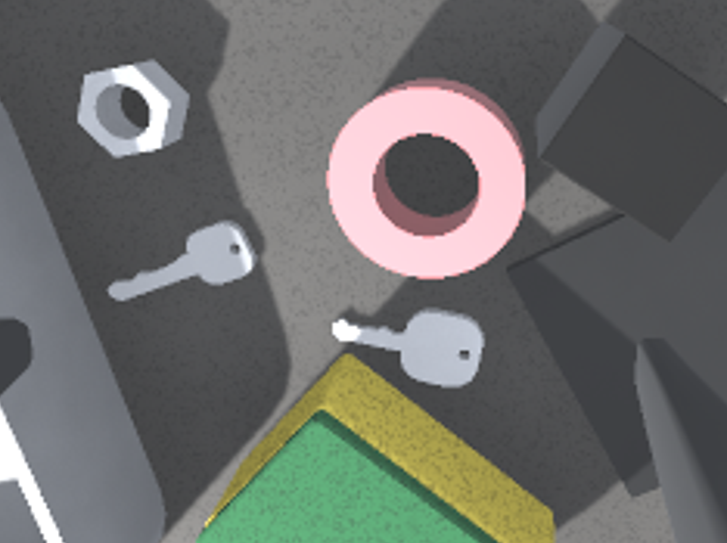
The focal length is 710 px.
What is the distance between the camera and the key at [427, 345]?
248 mm.
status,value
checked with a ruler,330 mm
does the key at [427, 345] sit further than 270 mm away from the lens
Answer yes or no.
Yes.
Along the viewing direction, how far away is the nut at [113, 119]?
313 mm.
